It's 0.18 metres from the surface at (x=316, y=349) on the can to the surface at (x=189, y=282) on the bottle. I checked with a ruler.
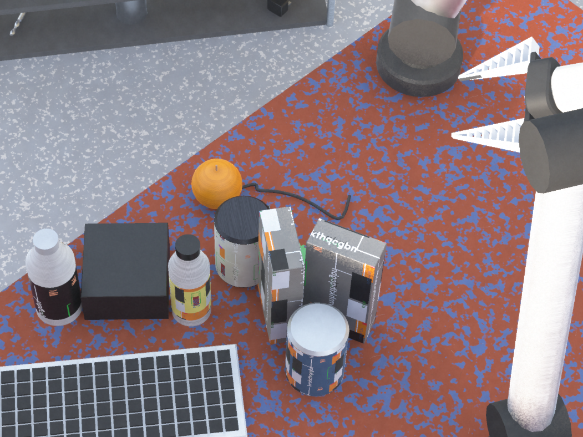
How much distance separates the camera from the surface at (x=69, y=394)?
1.75 metres.
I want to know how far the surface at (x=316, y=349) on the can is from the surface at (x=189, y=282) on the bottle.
Straight line: 0.18 metres.
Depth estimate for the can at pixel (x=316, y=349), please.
The camera is 1.69 metres from the can at pixel (x=316, y=349).
